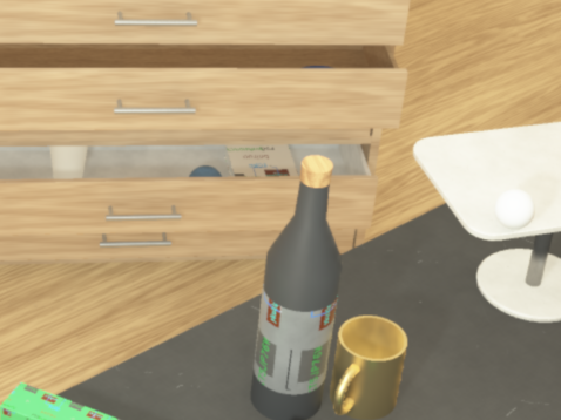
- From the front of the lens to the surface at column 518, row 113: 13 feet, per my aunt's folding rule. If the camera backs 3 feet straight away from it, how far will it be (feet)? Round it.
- That comes to 16 feet.
